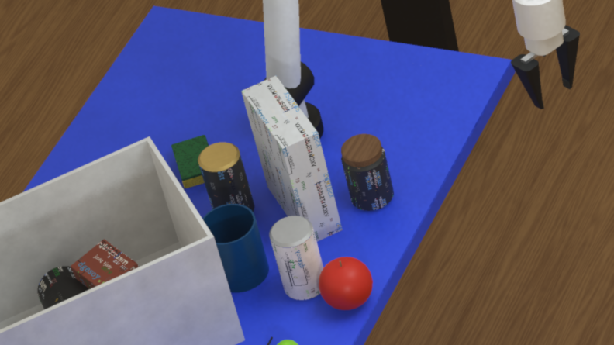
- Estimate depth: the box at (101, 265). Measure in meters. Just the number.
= 3.75
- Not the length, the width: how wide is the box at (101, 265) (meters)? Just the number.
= 0.08
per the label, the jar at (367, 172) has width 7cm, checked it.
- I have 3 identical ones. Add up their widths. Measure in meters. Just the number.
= 0.21
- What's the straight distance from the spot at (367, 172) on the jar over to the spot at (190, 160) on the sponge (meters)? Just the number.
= 0.35
